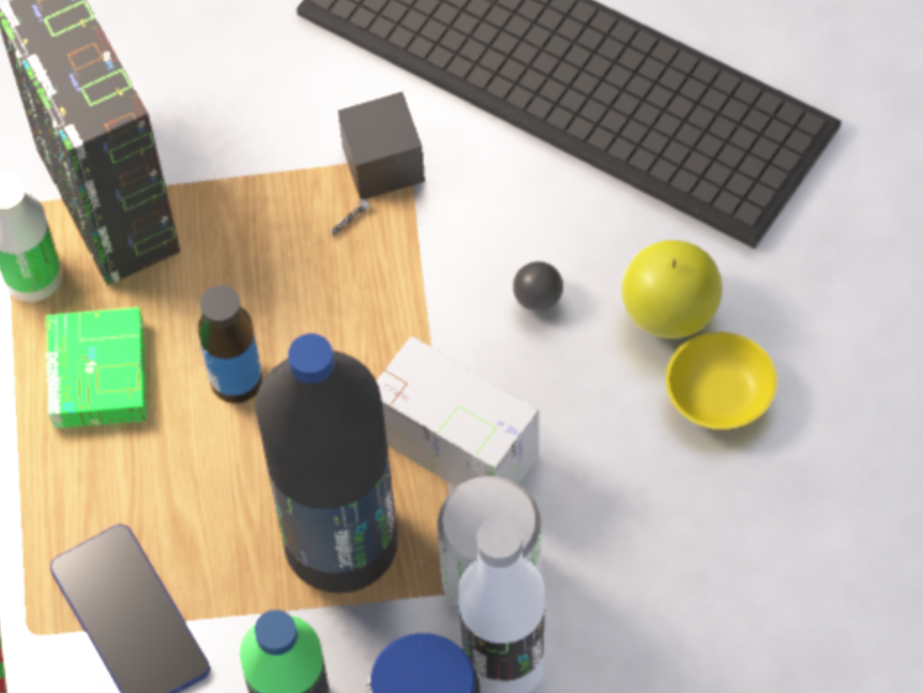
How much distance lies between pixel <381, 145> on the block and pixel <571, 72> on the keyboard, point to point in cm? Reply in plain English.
roughly 18 cm

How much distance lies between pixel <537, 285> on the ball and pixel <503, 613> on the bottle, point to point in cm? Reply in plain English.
34 cm

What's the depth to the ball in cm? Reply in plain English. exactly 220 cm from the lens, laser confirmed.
You said it's 220 cm.

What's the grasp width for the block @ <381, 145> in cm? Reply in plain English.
6 cm wide.

